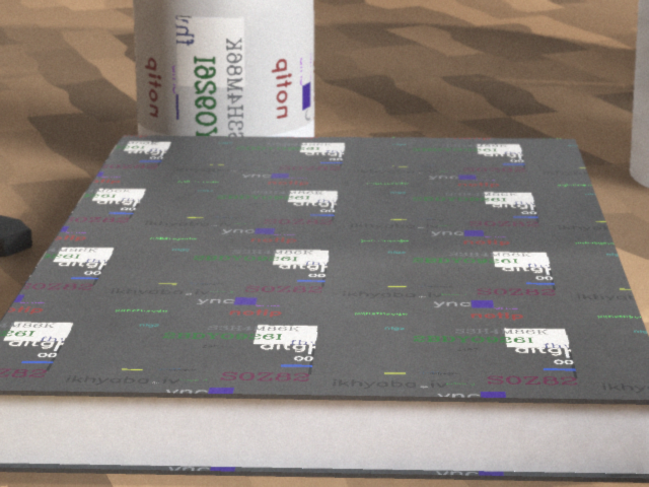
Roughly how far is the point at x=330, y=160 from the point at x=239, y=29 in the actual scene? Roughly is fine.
6 cm

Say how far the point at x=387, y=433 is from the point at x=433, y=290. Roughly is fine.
6 cm

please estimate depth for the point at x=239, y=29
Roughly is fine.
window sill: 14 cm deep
52 cm

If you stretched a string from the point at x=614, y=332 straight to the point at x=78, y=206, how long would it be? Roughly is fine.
16 cm

